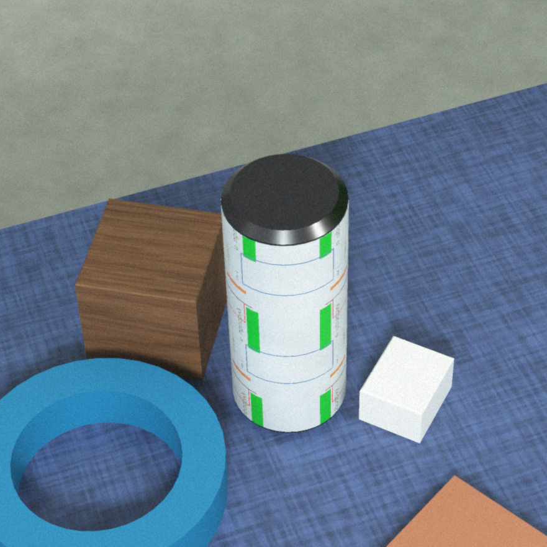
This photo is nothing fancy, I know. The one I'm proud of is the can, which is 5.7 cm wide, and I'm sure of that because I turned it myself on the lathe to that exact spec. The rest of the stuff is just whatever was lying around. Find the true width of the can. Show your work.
True span = 5.7 cm (from the question)
There's nothing to calculate: the width is 5.7 cm.
